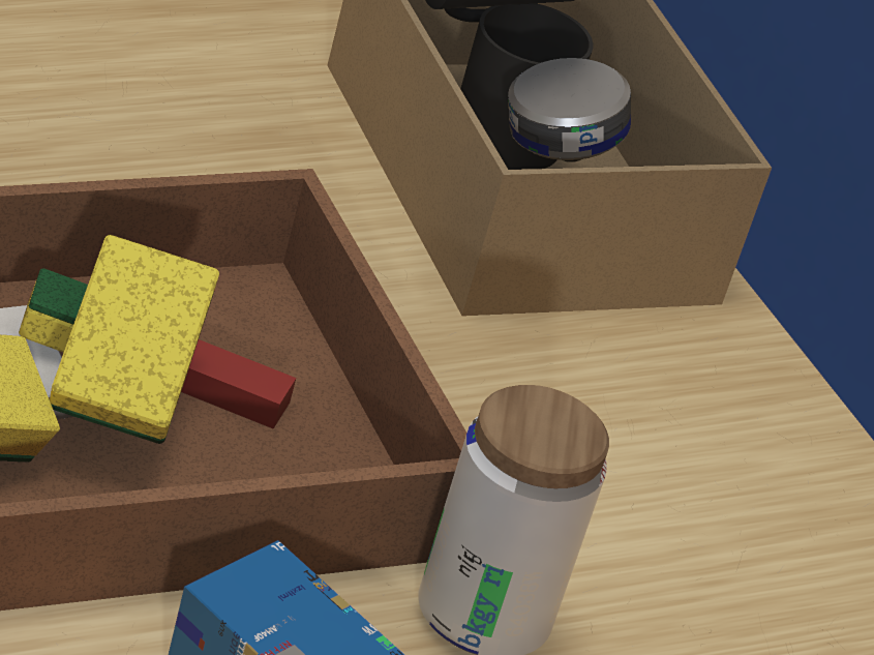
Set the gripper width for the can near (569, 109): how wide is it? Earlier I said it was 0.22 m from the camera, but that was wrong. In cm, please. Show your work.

Distance from the camera ≈ 196.0 cm
Endpoints: (509, 109), (630, 109)
Size in pixels = 630 - 509 = 121 px
Focal length ≈ 2830 px
True size = distance from the camera · size in pixels / focal length = 196.0 · 121 / 2830 = 8.4 cm
